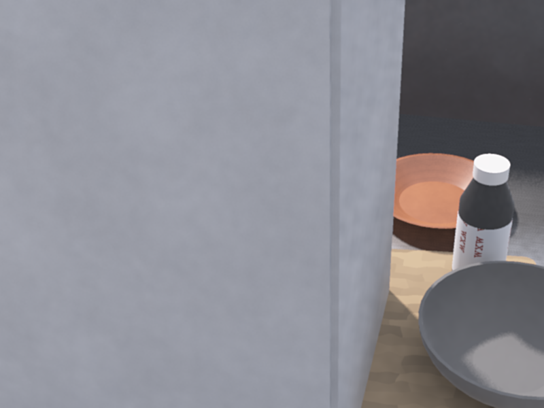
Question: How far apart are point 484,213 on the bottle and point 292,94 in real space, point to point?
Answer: Around 0.361 metres.

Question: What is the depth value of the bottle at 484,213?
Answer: Around 0.718 metres.

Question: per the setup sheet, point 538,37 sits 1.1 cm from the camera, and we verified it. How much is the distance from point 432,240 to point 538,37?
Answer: Around 0.382 metres.

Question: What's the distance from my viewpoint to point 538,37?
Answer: About 1.068 metres, going by the photo. Is 1.1 cm a typo?

